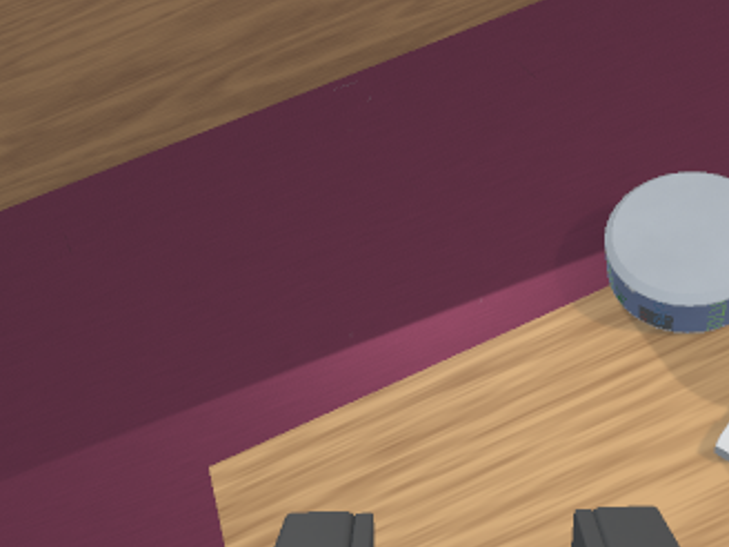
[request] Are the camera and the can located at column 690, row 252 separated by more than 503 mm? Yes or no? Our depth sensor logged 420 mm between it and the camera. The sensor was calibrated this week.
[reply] No
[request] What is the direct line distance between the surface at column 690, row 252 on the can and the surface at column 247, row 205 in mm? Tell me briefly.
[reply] It comes to 331 mm.
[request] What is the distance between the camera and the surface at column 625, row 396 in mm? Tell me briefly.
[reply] 425 mm from the camera.
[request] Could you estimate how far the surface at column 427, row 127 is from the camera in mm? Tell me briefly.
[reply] It's 598 mm away.
